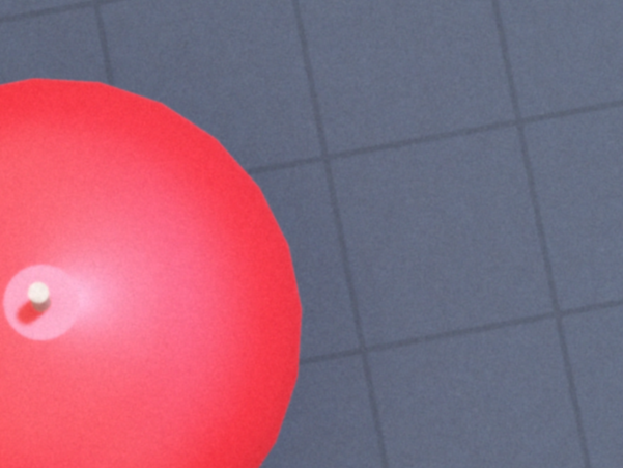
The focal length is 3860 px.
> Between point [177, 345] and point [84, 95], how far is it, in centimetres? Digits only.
3.8
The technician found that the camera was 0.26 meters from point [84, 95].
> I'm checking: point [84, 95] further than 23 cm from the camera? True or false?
True.
